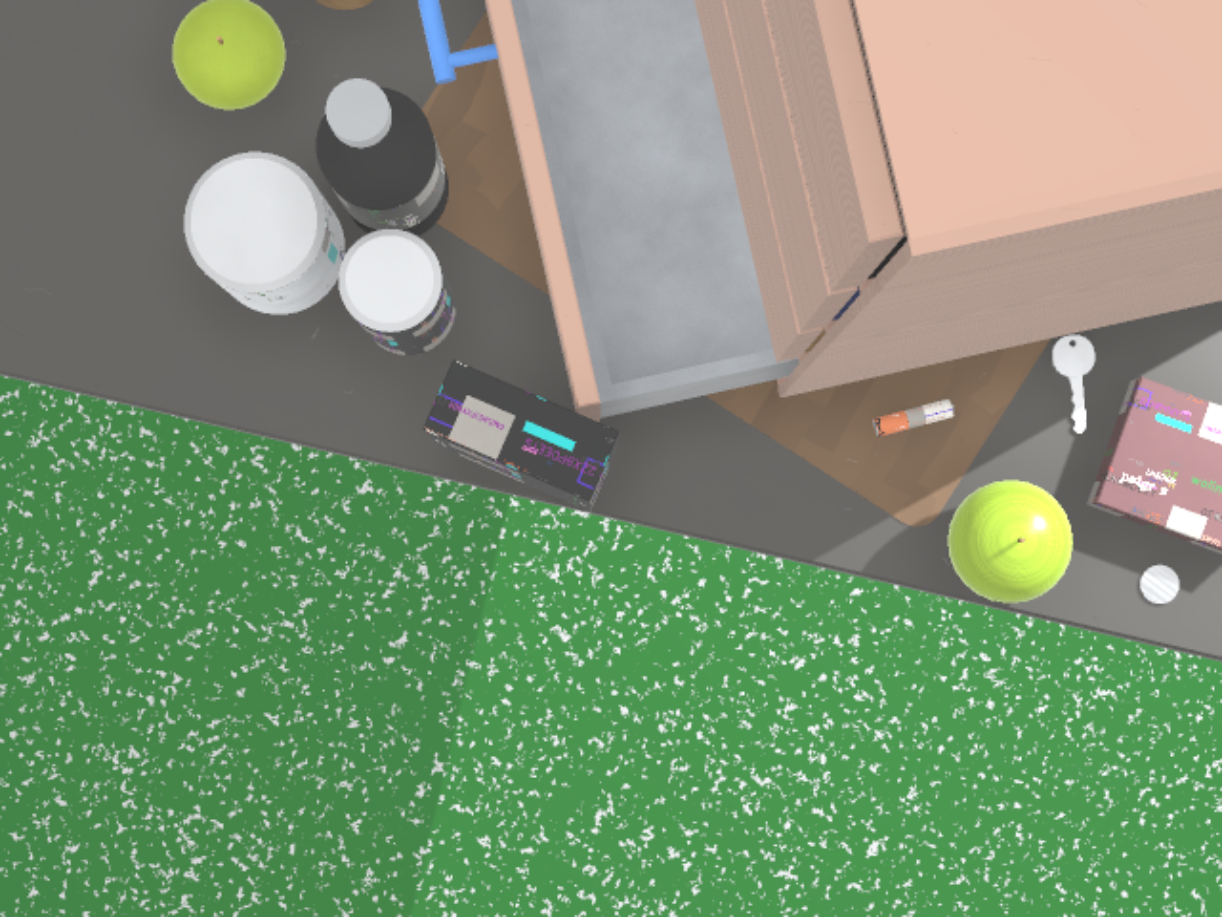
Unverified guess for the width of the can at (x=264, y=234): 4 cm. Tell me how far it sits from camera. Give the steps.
Real size: about 7.1 cm
Edge pixels: (217, 281), (314, 184)
Apparent size = sqrt((314 - 217)^2 + (281 - 184)^2) = 137 px
Focal length: about 2520 px
Depth = focal length * real size / apparent size = 2520 * 7.1 / 137 = 130.6 cm
